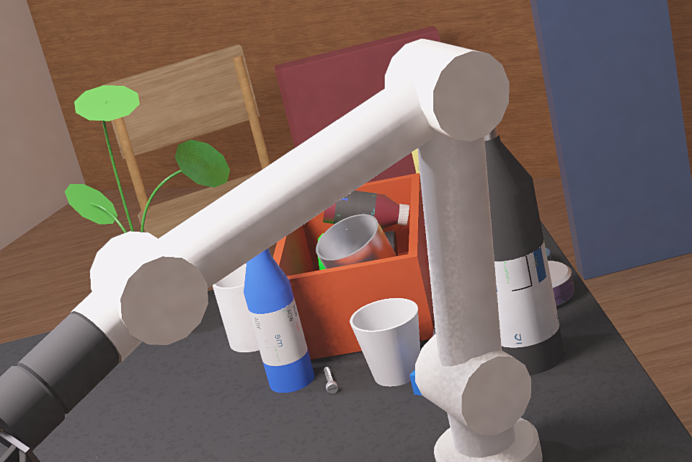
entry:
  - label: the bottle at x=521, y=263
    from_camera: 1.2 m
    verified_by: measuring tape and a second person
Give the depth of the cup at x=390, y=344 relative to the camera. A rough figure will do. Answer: It's 1.3 m away.
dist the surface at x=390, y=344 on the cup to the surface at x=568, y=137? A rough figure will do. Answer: I get 1.7 m.
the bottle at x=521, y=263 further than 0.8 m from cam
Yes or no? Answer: yes
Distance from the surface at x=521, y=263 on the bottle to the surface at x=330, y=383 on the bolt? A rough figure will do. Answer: It comes to 0.2 m.
